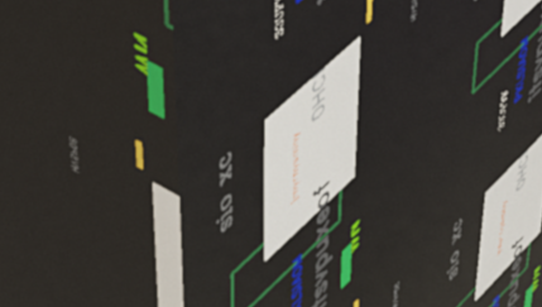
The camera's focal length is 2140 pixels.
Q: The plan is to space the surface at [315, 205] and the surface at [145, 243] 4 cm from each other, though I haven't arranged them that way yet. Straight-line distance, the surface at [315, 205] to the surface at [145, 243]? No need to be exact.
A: Approximately 5 cm.
